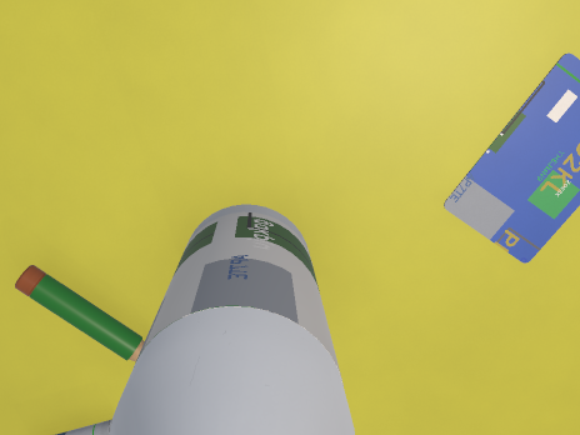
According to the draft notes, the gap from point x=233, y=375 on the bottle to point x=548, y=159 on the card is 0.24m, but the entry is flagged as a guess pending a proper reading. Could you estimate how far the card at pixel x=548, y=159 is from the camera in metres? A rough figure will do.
Roughly 0.26m
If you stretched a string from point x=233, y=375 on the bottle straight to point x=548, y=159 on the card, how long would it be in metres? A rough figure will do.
Roughly 0.2m
